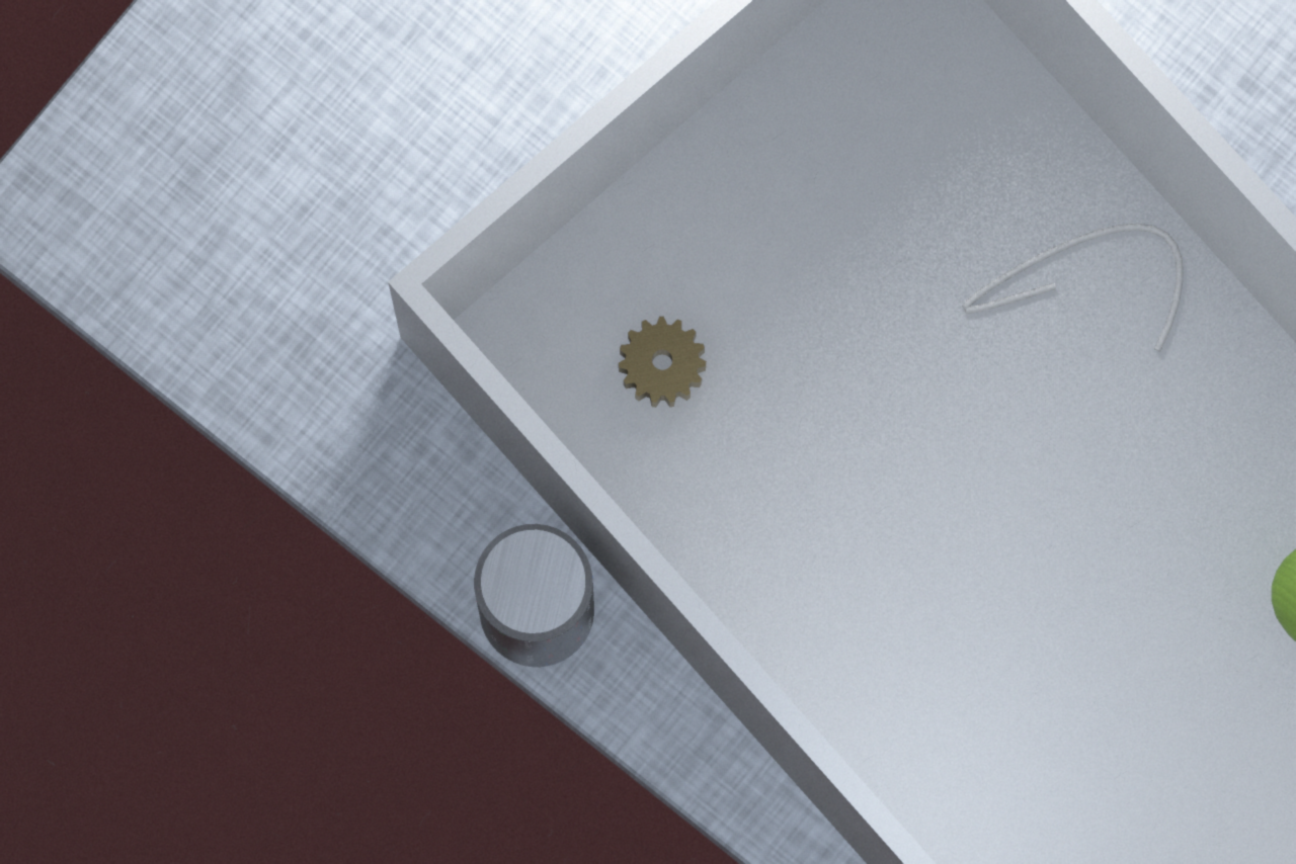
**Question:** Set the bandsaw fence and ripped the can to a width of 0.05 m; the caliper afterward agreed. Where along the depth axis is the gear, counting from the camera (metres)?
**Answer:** That's 2.58 m.

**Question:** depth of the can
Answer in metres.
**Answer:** The depth is 2.49 m.

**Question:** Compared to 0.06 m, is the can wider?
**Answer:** no

